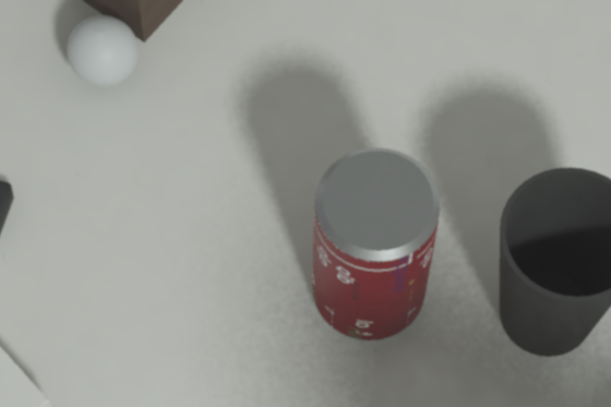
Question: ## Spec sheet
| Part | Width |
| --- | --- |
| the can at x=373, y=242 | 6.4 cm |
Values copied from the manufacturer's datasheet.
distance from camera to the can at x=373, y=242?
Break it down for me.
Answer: True span = 6.4 cm (as stated)
Edge pixels: (313, 241), (433, 246)
Span in the image = √((433 - 313)² + (246 - 241)²) = 120 px
Focal length ≈ 1820 px
Depth = focal length · true span / span in the image = 1820 · 6.4 / 120 = 97.1 cm
